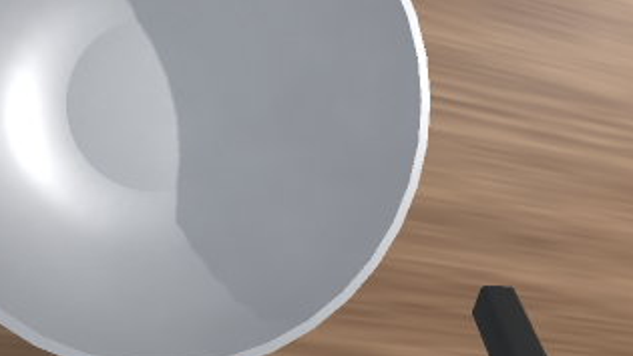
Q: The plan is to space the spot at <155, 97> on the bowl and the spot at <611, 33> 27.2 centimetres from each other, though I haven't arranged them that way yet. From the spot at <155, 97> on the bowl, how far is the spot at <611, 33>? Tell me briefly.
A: Around 20.6 centimetres, point to point.
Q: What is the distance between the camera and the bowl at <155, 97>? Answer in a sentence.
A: I'd estimate 21.5 centimetres.
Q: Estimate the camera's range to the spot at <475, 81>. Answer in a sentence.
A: The spot at <475, 81> sits about 27.3 centimetres away.
